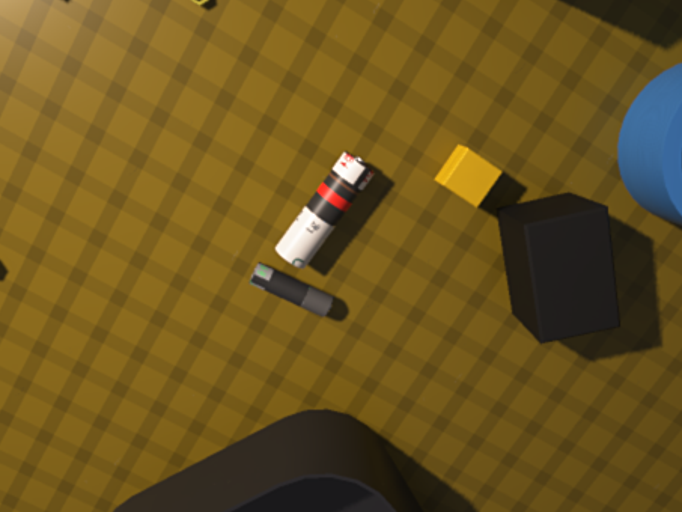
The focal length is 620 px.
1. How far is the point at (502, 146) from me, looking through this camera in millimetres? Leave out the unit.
365
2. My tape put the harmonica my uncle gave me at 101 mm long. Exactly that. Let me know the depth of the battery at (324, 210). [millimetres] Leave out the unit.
348
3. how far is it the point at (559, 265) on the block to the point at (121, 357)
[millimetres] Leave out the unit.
267
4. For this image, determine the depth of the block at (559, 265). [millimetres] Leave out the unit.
329
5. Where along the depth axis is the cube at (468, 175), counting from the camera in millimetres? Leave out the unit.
344
